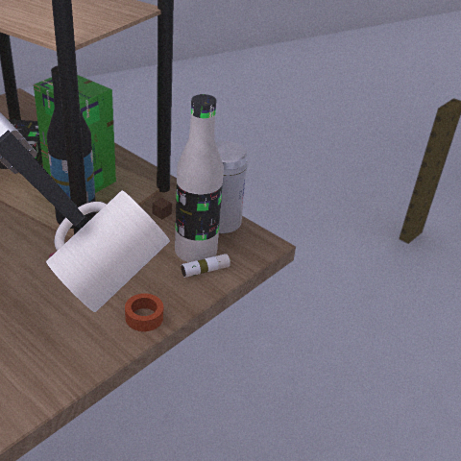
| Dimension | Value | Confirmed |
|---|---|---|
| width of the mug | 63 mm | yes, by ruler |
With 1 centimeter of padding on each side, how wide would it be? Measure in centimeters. Going by the figure you gave, it's 8.3 centimeters.
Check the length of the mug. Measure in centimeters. 9.5 centimeters end to end.
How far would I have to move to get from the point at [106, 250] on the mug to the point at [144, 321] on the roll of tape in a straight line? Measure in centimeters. 22 centimeters
